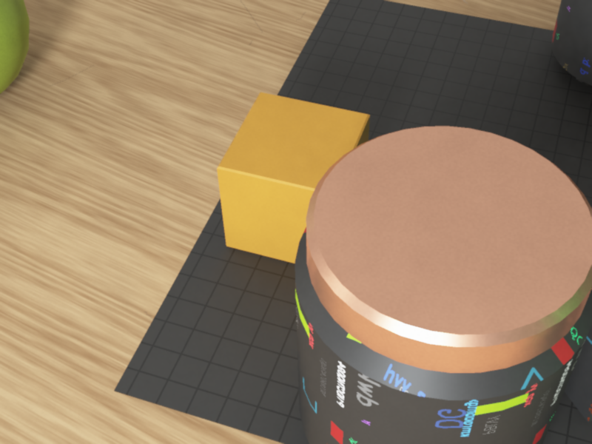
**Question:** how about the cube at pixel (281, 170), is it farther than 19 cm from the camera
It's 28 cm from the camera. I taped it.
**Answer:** yes

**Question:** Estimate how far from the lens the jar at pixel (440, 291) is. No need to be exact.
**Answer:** 19 cm

